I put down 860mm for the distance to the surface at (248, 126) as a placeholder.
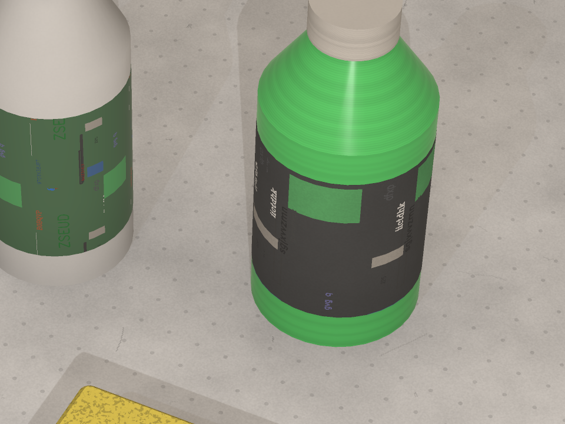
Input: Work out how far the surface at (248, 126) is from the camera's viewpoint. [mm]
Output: Approx. 881 millimeters
